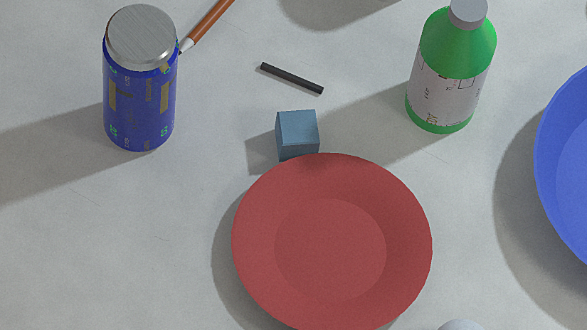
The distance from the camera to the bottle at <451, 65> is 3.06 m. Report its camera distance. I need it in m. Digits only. 3.06
